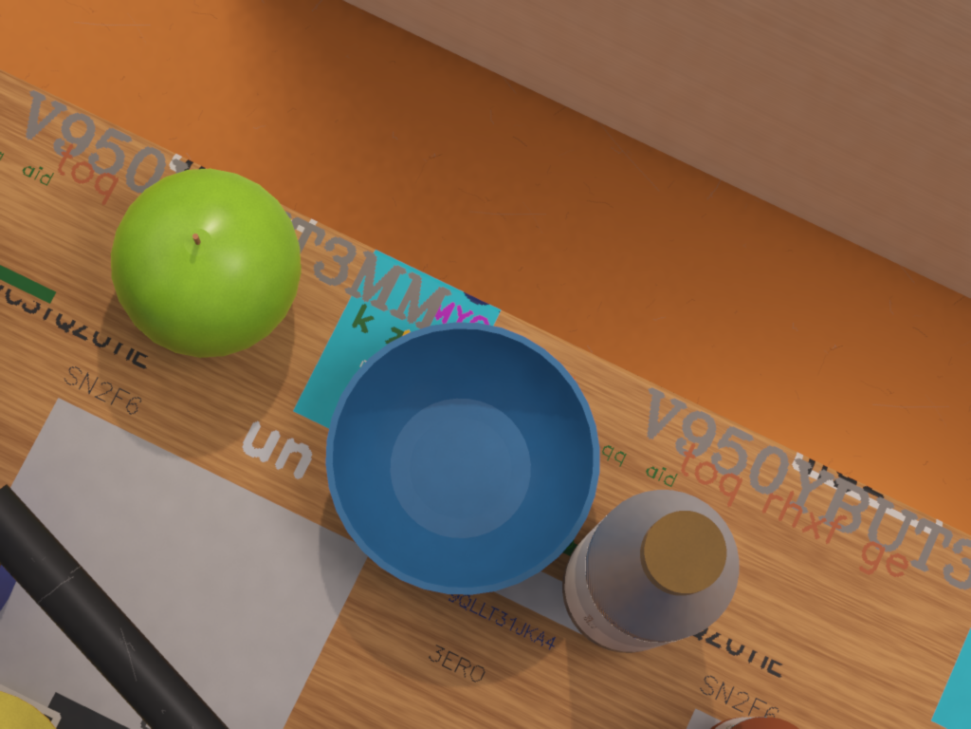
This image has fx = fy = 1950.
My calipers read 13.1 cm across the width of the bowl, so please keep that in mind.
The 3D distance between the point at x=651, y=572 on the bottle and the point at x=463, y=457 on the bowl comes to 22.5 cm.
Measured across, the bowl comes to 13.1 cm.
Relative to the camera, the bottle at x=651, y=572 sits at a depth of 77.3 cm.
